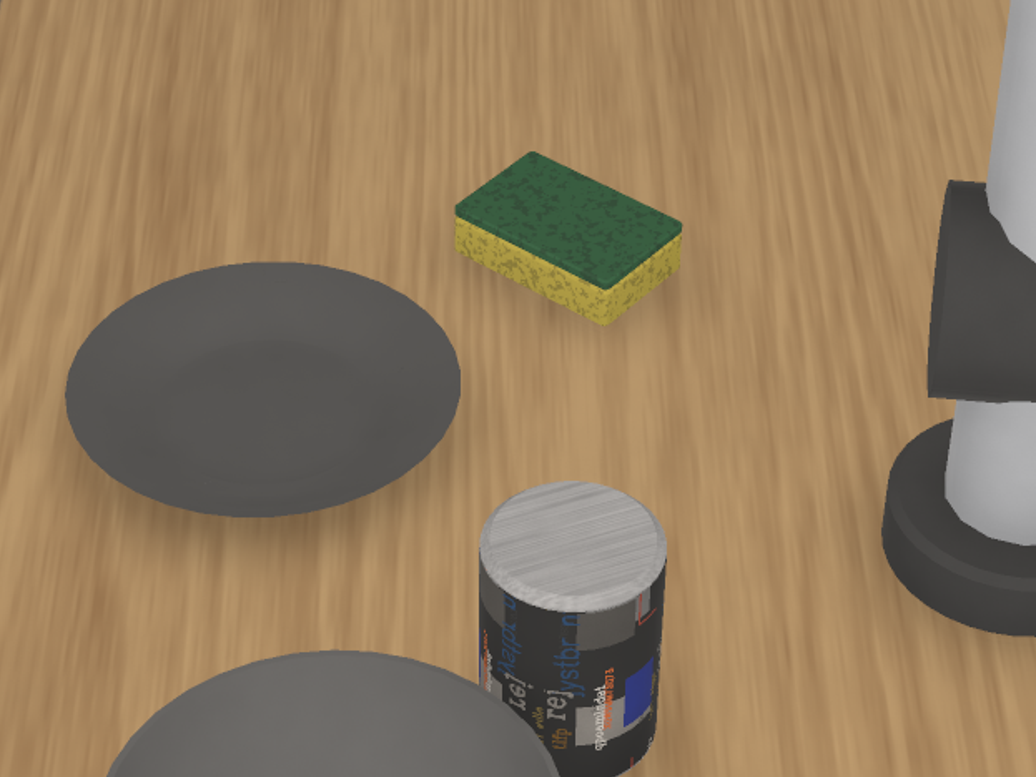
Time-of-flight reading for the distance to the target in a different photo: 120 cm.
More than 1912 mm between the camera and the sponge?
no

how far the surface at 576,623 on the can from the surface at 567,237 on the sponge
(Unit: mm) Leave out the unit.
344

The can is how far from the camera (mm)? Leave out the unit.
1116

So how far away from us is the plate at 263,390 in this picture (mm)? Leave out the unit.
1364

